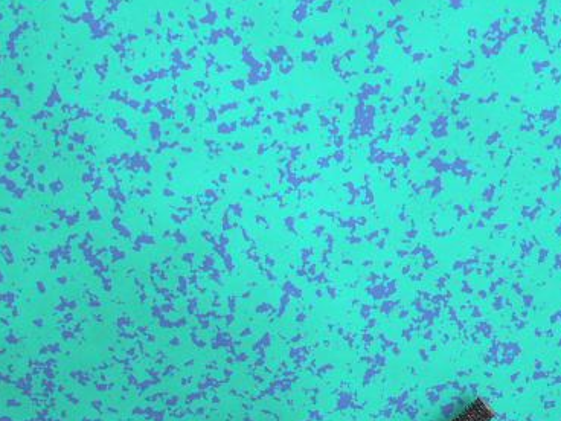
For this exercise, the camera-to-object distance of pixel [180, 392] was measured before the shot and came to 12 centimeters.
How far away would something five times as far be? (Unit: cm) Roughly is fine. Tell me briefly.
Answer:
It works out to 60 centimeters.
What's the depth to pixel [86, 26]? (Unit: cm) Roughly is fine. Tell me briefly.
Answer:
It's 11 centimeters away.
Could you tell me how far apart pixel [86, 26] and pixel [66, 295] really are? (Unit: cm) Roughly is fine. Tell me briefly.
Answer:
I get 6 centimeters.
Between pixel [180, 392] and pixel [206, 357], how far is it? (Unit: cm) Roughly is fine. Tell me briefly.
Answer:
I get 1 centimeter.
